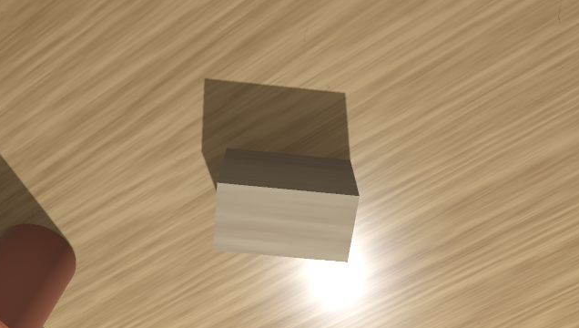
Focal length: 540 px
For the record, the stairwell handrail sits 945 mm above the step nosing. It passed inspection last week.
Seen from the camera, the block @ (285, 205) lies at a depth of 243 mm.
